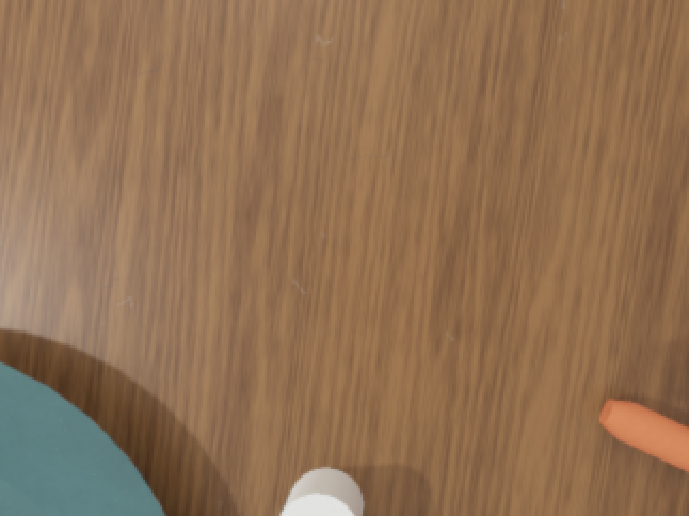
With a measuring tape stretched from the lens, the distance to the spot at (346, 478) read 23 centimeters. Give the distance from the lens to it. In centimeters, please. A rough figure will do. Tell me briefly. 23 centimeters from the camera.
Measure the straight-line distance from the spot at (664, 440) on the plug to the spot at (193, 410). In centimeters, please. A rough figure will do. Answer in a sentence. It comes to 15 centimeters.
